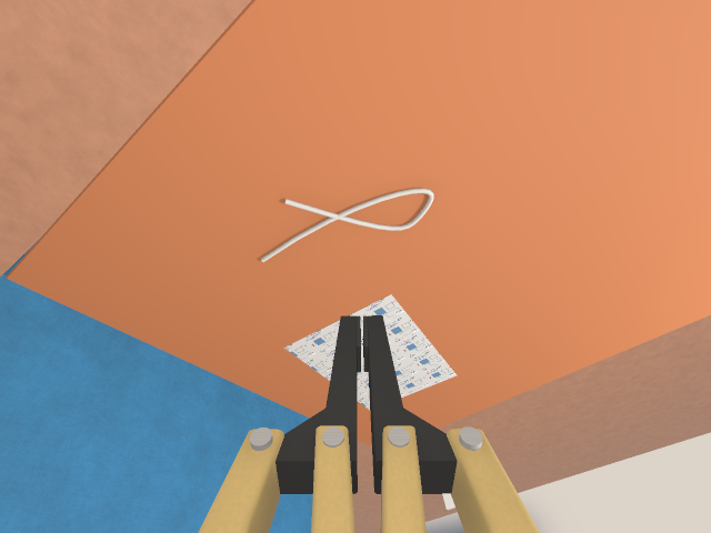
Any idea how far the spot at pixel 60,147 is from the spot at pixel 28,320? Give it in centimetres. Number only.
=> 70.8
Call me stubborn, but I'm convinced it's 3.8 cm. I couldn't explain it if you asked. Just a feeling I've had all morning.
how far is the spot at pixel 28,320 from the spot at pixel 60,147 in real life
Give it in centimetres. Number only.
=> 70.8
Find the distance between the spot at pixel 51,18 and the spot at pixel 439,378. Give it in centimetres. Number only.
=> 121.7
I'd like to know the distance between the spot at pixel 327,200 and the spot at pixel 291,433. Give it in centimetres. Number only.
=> 35.4
